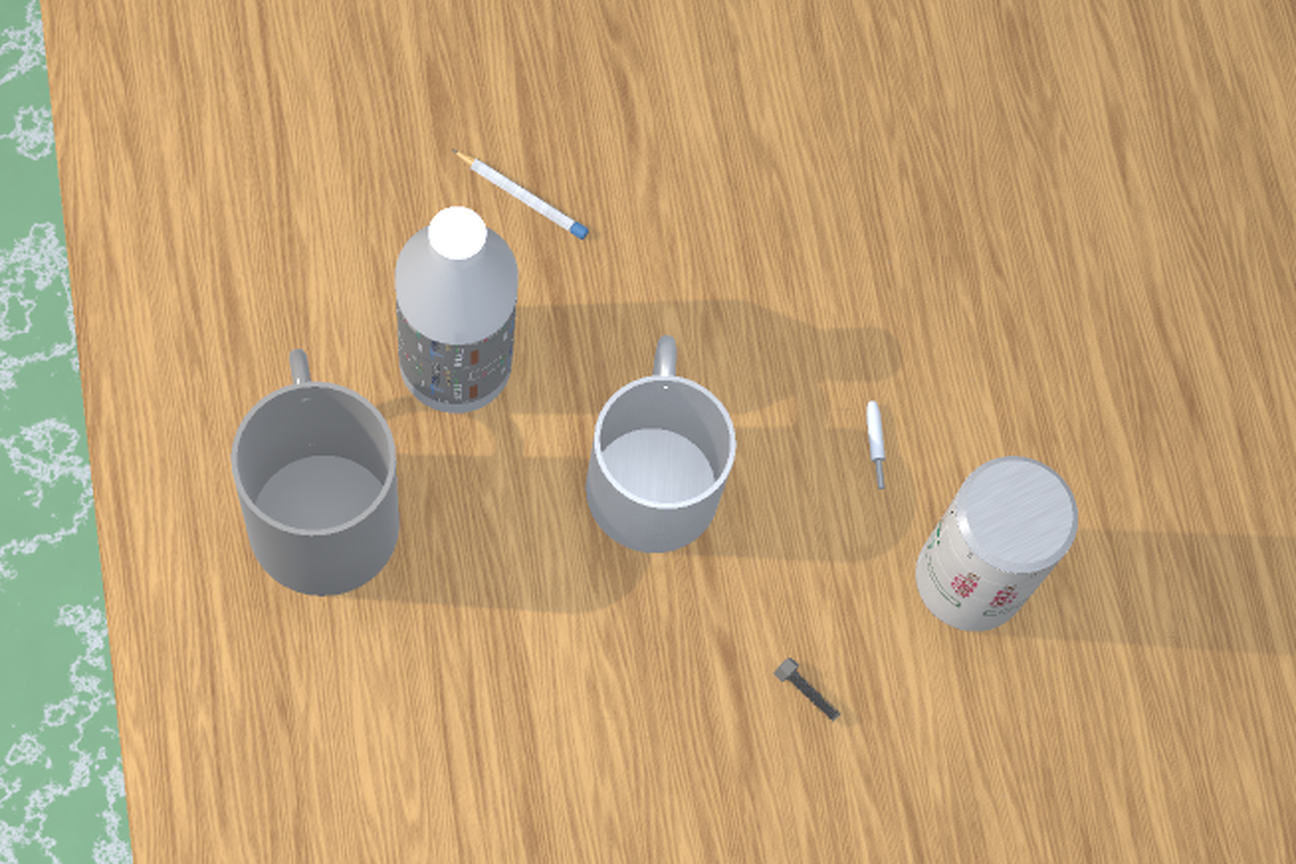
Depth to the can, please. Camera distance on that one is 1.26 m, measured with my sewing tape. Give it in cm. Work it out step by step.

Distance from the camera ≈ 126.0 cm, as given
So the depth is 126.0 cm.
